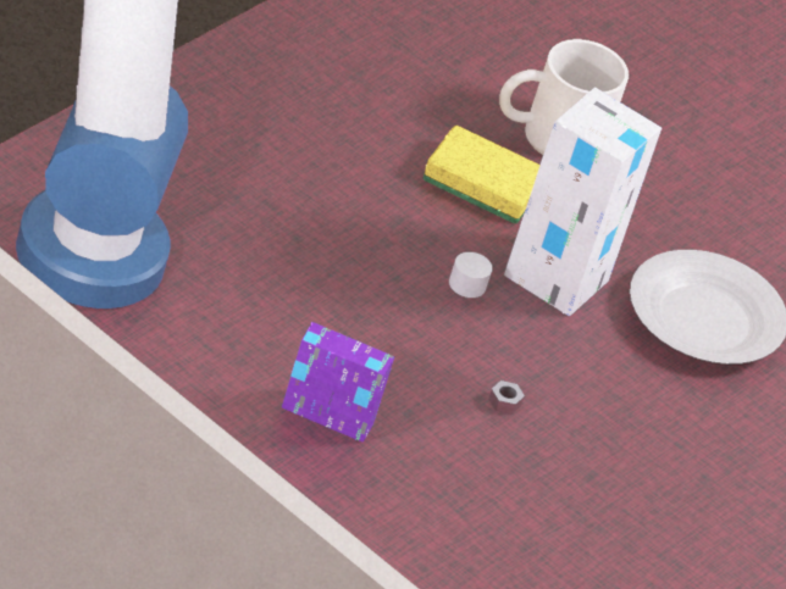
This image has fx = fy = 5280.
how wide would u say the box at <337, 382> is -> Around 0.3 ft across.
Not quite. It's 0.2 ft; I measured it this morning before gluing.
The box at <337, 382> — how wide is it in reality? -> Based on your figure, 0.2 ft.
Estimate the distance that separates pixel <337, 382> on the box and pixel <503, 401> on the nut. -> It comes to 0.4 ft.
